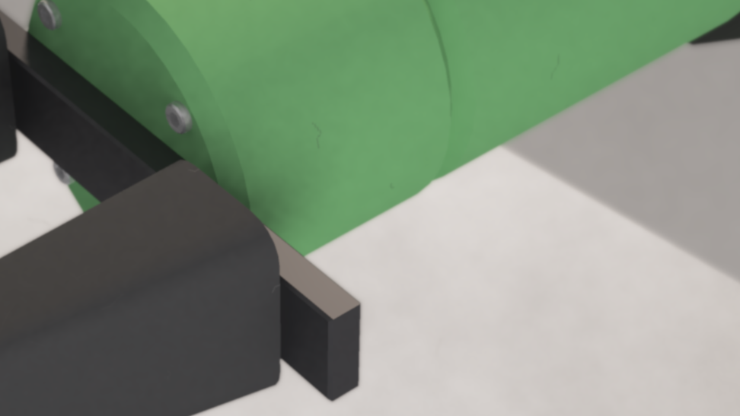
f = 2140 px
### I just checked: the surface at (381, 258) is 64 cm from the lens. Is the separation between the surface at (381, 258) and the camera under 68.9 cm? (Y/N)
Y

